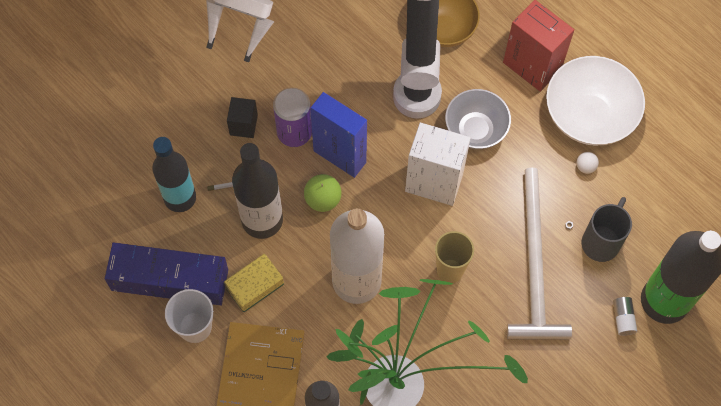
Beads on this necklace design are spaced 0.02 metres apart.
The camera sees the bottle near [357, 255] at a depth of 2.02 metres.
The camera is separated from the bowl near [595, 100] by 2.39 metres.
